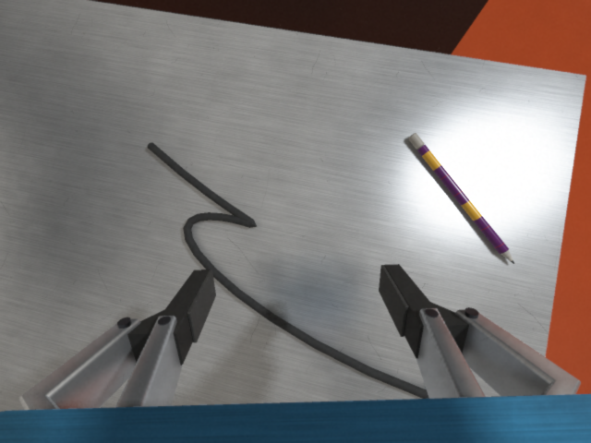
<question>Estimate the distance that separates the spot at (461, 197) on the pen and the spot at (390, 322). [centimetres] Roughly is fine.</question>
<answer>About 12 centimetres</answer>
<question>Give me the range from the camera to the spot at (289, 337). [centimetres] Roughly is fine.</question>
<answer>About 23 centimetres</answer>
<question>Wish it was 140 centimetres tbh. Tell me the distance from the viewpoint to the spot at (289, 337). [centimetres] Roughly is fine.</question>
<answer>About 23 centimetres</answer>
